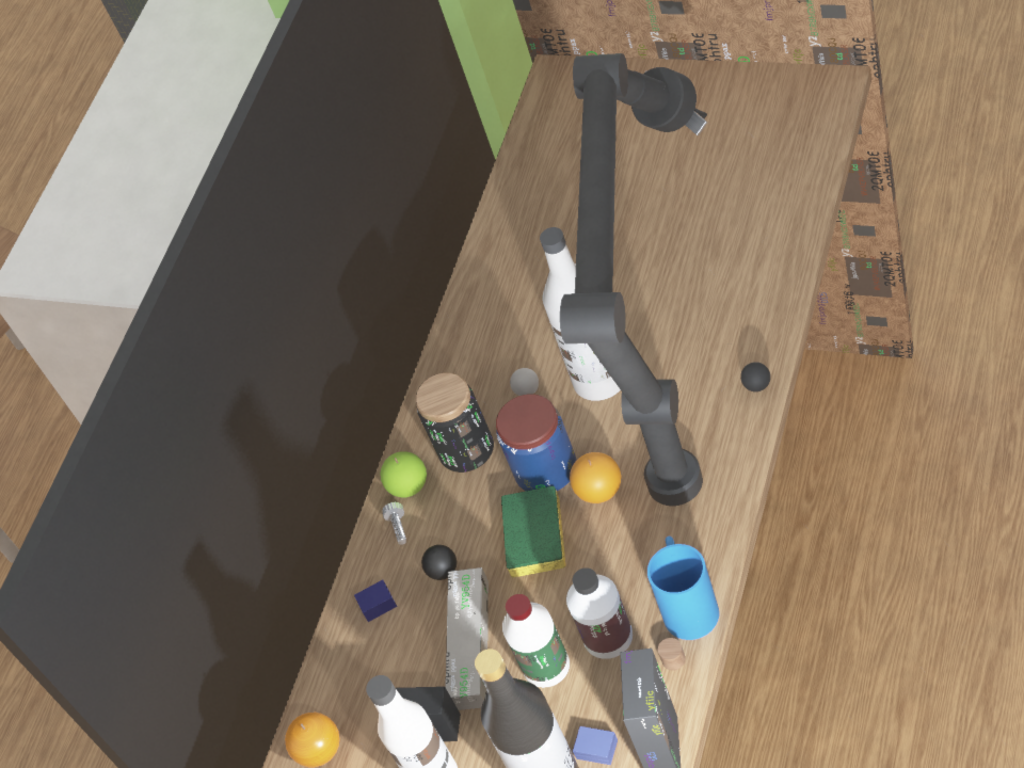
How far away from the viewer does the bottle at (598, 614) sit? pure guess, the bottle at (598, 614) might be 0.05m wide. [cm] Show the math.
True size ≈ 6.2 cm
Endpoints: (575, 622), (622, 602)
Size in pixels = √((622 - 575)² + (622 - 602)²) = 51 px
Focal length ≈ 1890 px
Distance from the camera = focal length · true size / size in pixels = 1890 · 6.2 / 51 = 229.8 cm
